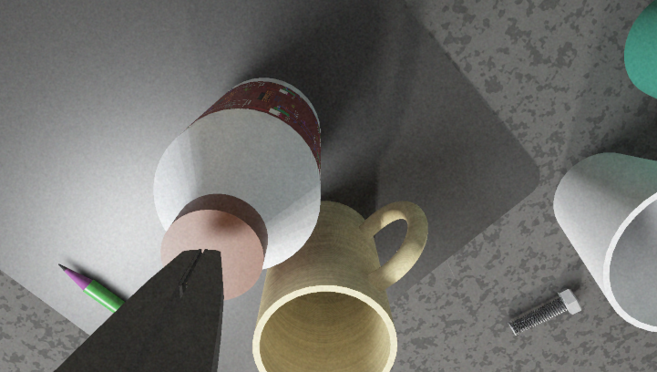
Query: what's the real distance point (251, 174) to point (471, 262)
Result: 208 millimetres.
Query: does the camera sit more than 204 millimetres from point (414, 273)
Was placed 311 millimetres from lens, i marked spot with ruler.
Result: Yes.
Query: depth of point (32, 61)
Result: 265 millimetres.
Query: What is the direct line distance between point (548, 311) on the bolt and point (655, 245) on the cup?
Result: 73 millimetres.
